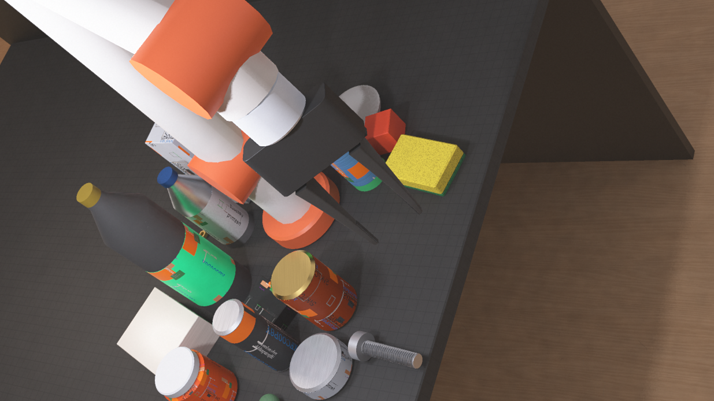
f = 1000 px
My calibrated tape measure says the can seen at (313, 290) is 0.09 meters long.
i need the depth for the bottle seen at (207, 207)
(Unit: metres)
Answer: 1.09 meters
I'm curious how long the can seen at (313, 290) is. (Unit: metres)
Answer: 0.09 meters
